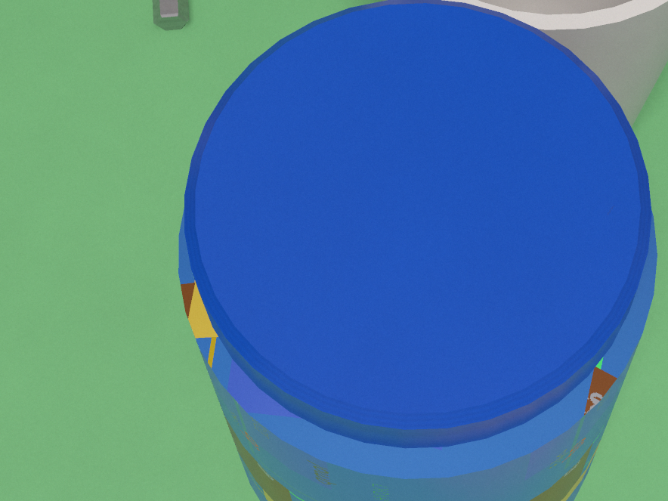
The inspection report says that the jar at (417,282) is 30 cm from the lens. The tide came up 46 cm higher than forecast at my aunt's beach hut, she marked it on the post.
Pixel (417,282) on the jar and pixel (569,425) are 4 cm apart.
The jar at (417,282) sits 30 cm from the camera.
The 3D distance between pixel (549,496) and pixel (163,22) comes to 18 cm.
